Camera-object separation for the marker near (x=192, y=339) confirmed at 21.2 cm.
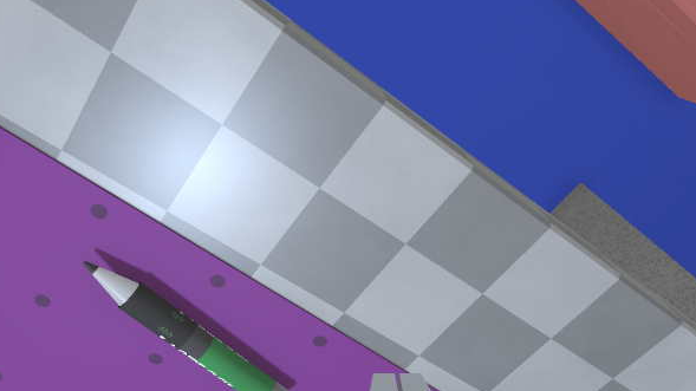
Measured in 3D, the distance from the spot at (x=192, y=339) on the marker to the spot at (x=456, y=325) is 12.4 cm.
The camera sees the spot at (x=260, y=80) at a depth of 17.8 cm.
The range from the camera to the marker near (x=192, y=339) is 21.2 cm.
